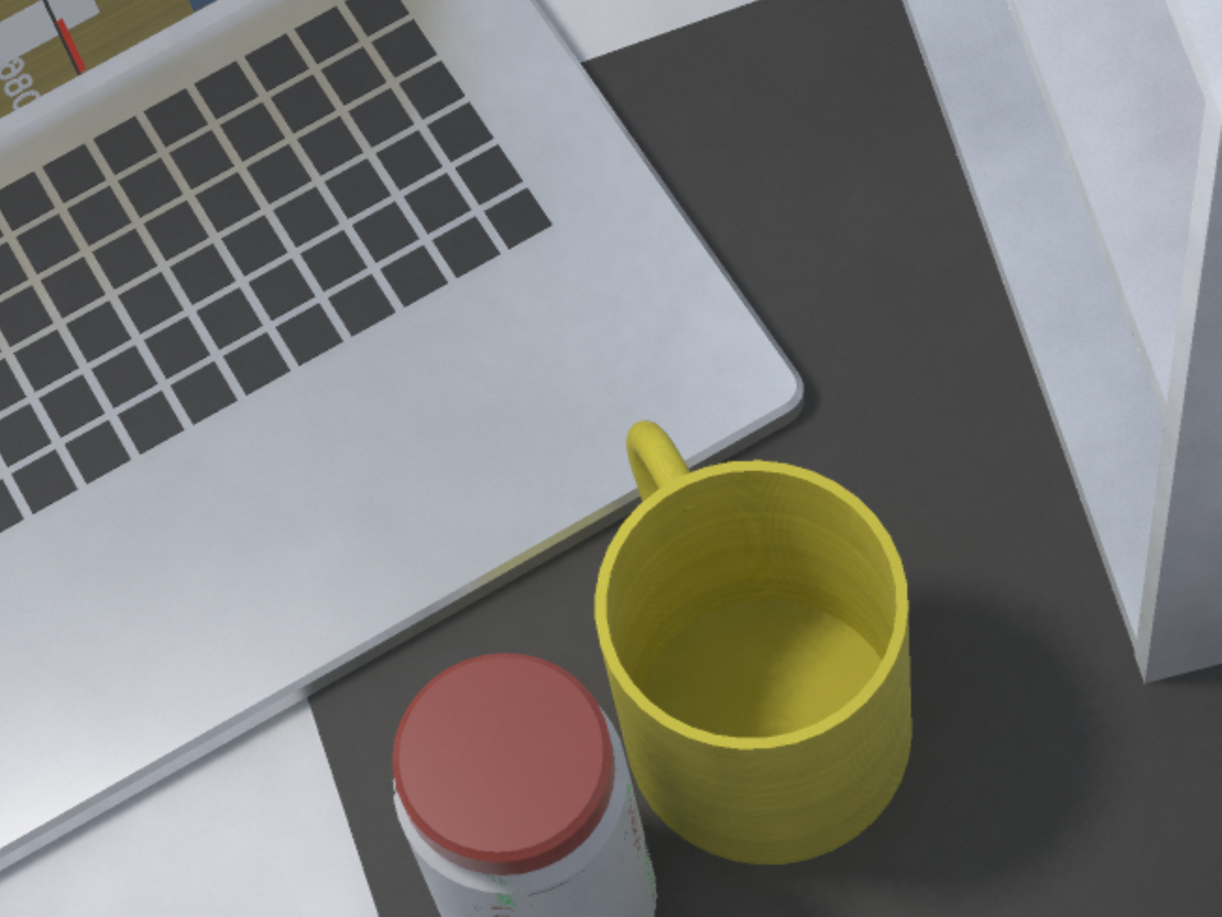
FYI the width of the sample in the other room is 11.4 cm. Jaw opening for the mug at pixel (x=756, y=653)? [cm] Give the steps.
Distance from the camera ≈ 90.4 cm
Opposite edges: (600, 642), (908, 642)
Size in the image = 908 - 600 = 308 px
Focal length ≈ 3360 px
Actual size = distance from the camera · size in the image / focal length = 90.4 · 308 / 3360 = 8.3 cm
